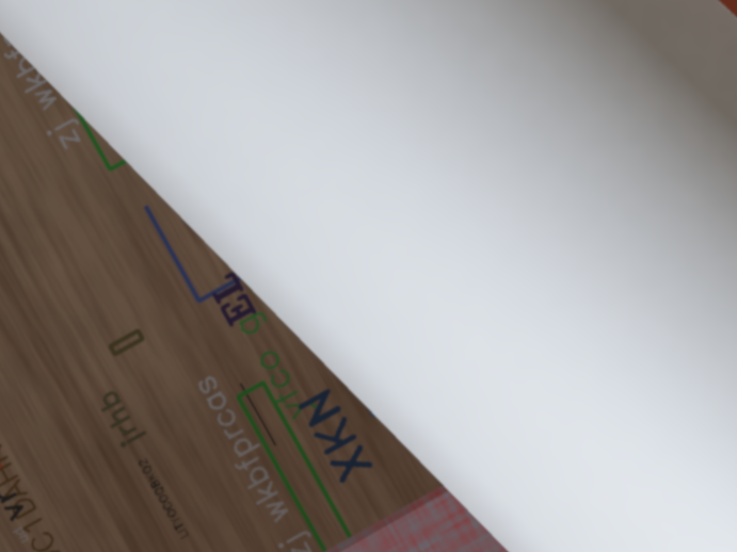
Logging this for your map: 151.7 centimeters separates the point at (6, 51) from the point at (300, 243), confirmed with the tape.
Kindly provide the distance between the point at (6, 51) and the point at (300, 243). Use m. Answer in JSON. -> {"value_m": 1.517}
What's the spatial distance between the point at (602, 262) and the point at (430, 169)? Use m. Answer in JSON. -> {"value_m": 0.032}
